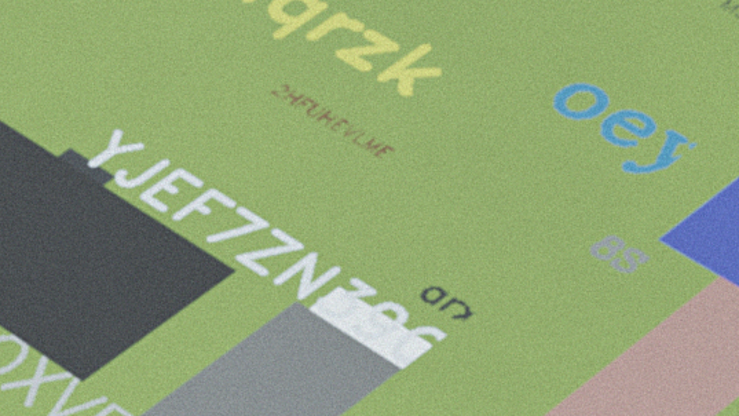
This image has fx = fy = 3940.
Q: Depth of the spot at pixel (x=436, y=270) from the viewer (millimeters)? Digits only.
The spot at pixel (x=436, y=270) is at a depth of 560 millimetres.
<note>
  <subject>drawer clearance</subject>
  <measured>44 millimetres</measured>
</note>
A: 560
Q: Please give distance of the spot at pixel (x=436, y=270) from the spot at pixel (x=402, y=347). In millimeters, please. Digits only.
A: 16
